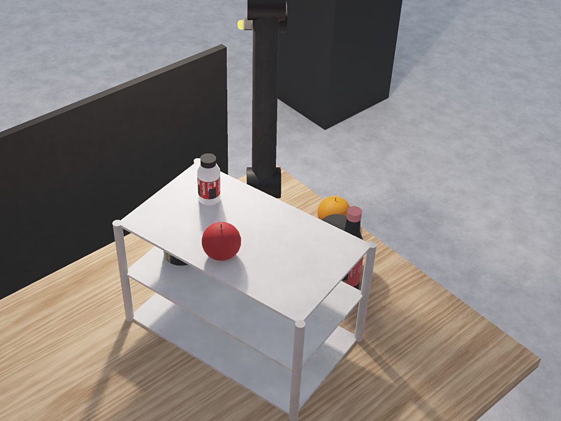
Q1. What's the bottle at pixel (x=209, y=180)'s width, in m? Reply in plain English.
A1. My estimate is 0.04 m.

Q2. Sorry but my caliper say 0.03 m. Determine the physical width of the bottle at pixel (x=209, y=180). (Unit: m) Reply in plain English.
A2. 0.03 m wide.

